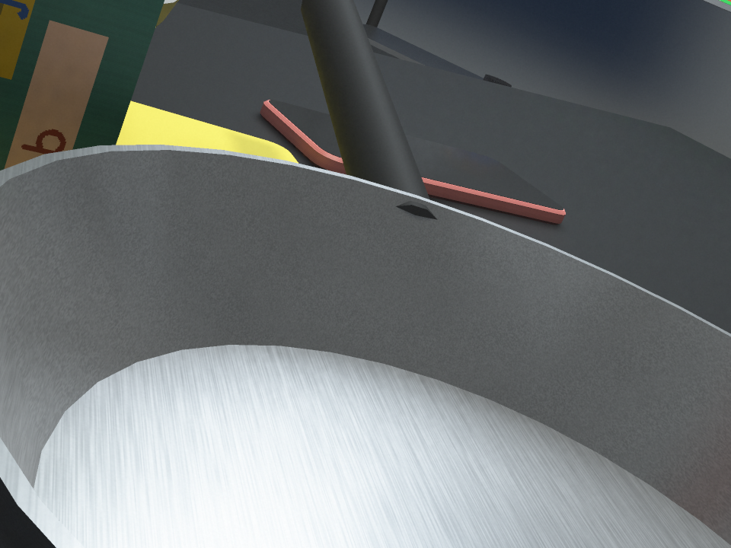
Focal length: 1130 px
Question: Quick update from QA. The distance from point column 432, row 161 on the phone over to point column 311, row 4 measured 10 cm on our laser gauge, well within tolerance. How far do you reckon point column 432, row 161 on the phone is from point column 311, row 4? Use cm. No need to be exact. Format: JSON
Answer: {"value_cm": 10}

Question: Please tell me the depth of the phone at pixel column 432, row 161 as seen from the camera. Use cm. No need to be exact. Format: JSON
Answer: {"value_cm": 41}

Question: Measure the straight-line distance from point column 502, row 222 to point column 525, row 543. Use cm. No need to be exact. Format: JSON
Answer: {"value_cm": 22}

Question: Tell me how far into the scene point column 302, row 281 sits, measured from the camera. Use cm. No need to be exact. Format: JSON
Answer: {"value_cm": 22}

